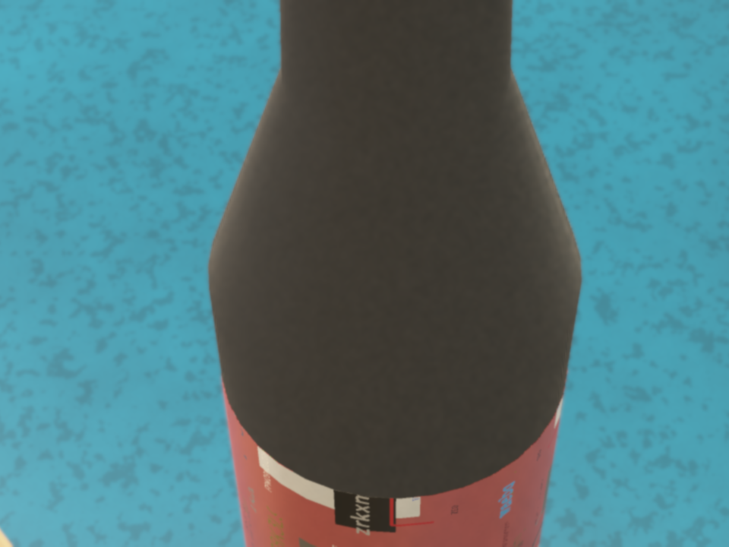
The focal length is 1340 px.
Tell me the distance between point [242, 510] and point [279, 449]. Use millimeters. It comes to 44 millimetres.
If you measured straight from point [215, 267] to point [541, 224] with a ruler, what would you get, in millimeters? ~52 millimetres
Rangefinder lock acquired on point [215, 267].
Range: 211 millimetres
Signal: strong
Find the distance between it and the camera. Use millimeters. The depth is 211 millimetres.
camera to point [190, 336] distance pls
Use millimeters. Depth: 386 millimetres.
